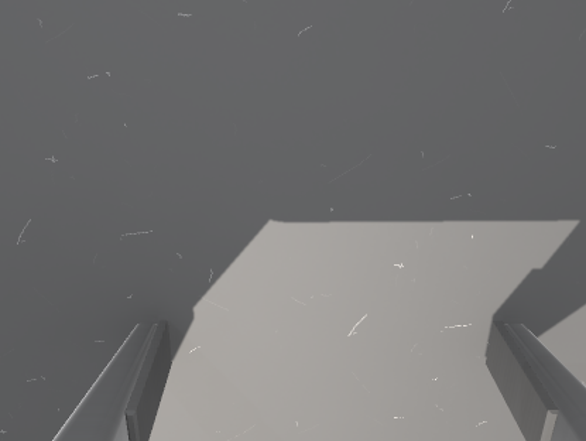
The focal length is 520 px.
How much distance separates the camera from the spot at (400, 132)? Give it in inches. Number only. 3.8
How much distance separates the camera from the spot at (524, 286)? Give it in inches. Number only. 4.4
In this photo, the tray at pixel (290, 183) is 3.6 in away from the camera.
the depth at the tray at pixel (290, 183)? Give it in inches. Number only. 3.6
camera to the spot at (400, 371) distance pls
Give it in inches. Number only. 4.3
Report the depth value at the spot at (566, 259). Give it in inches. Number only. 3.9
